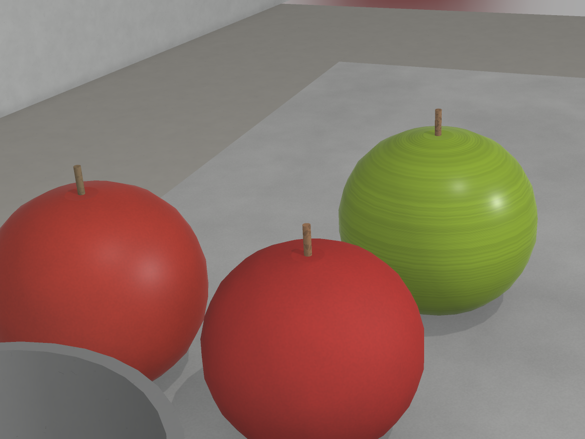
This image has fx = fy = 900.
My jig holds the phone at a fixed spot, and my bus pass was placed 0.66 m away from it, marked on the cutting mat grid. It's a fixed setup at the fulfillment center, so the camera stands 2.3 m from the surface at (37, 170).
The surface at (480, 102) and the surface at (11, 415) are 0.37 m apart.
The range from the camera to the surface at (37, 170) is 2.3 m.
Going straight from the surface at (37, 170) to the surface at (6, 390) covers 2.24 m.
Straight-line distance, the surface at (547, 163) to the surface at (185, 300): 0.21 m.
